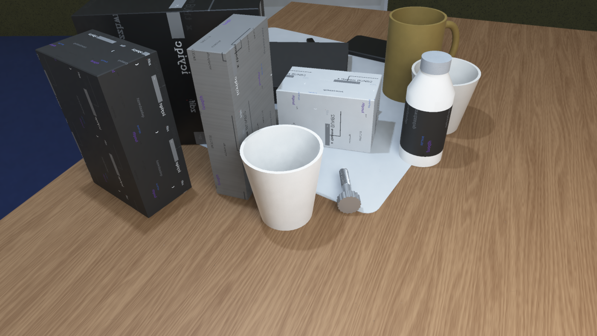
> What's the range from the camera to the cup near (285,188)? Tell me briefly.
It's 37.8cm away.
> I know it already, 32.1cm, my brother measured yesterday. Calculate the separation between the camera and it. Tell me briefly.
Based on your figure, 32.1cm.
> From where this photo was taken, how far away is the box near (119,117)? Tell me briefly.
That's 31.7cm.
